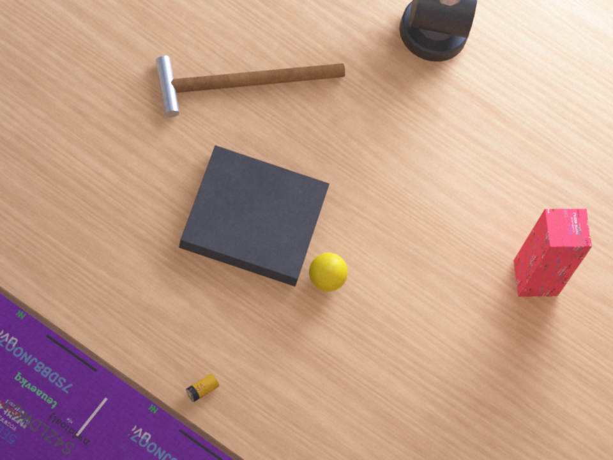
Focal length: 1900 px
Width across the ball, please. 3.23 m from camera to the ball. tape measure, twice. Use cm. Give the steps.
Distance from the camera = 323.0 cm (your figure)
Opposite edges: (309, 272), (347, 272)
Apparent span = 347 − 309 = 38 px
True span = distance from the camera × apparent span / focal length = 323.0 × 38 / 1900 = 6.5 cm
